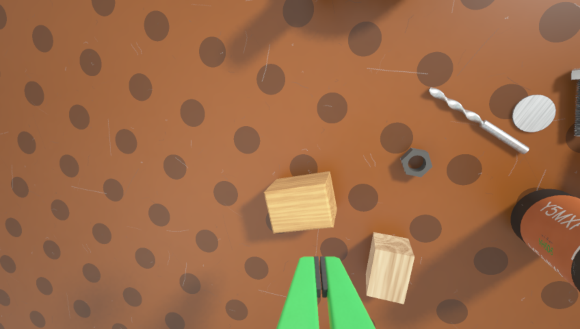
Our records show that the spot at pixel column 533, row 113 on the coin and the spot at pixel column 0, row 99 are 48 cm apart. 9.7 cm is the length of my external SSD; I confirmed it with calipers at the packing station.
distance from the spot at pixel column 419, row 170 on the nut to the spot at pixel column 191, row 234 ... 21.5 cm
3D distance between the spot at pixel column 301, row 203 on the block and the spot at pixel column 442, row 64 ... 14.1 cm
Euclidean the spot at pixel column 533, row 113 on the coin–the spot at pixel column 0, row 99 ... 48 cm
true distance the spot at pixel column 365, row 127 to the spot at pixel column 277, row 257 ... 14.2 cm
